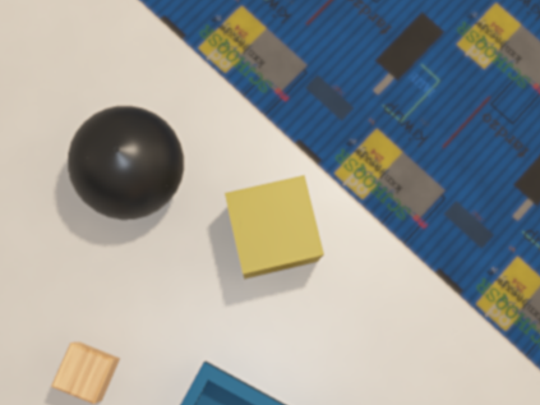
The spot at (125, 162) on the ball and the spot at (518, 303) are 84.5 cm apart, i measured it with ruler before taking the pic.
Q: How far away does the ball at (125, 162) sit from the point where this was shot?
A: Approx. 32 cm
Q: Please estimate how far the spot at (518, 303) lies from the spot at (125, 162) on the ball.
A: 84.5 cm
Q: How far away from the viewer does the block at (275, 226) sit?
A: Approx. 33.2 cm
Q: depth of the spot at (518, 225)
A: Approx. 106.5 cm
